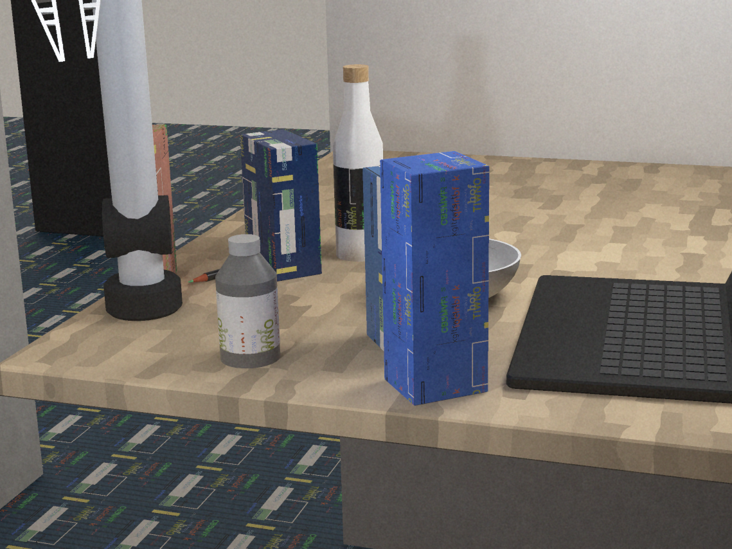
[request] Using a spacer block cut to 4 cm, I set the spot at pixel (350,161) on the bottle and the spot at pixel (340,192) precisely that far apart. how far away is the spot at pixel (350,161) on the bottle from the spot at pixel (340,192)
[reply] 4 cm
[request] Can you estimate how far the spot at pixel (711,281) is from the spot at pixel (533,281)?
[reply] approx. 18 cm
